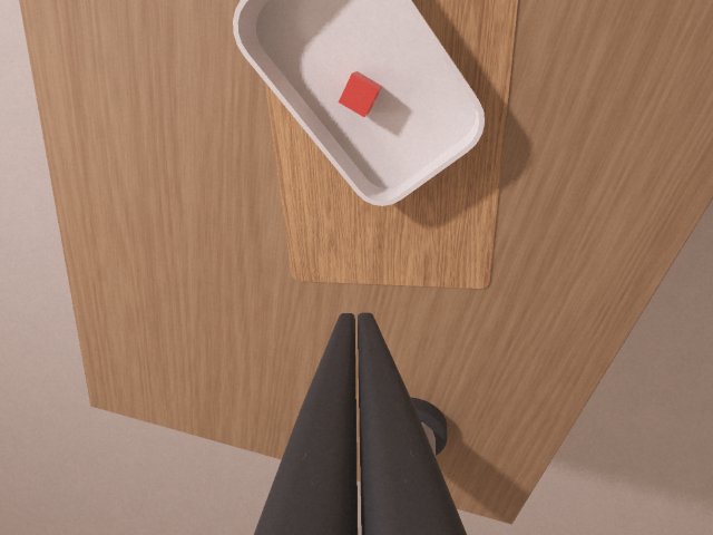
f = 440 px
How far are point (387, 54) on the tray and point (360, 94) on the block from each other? The distance is about 4.2 cm.
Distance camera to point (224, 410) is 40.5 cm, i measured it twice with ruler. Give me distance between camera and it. Based on your figure, 40.5 cm.
